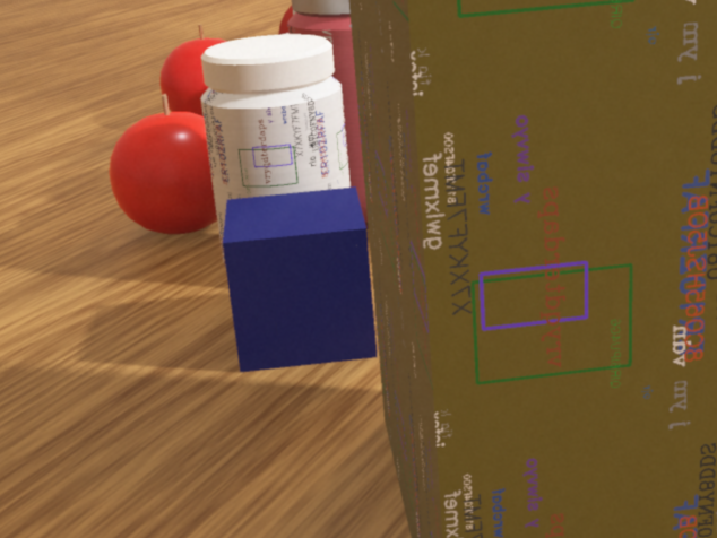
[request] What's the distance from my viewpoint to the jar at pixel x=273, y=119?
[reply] Approx. 48 cm.
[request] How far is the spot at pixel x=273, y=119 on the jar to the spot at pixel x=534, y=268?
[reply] Approx. 28.2 cm.
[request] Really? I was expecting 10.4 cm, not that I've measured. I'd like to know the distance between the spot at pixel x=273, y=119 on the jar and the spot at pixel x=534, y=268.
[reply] Approx. 28.2 cm.
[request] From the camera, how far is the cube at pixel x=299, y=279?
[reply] Approx. 42.4 cm.
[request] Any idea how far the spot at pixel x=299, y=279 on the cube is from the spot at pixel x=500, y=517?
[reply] Approx. 20.3 cm.
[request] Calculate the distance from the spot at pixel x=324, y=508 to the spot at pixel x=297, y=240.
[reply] Approx. 11.2 cm.
